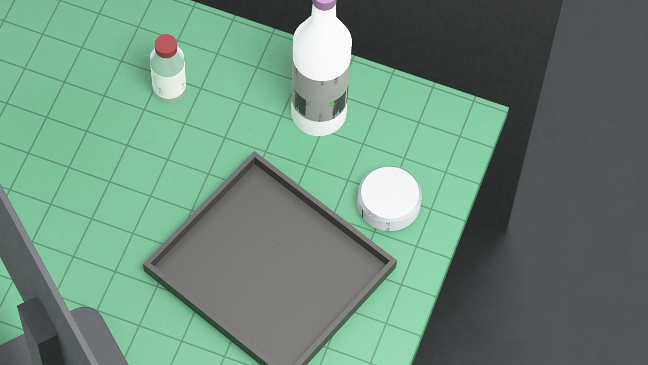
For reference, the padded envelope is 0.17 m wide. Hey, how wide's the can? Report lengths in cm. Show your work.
Distance ~ 266.2 cm
Edge pixels: (358, 195), (420, 201)
Apparent size = sqrt((420 - 358)**2 + (201 - 195)**2) = 62 px
Focal length ~ 2010 px
True size = distance * apparent size / focal length = 266.2 * 62 / 2010 = 8.2 cm
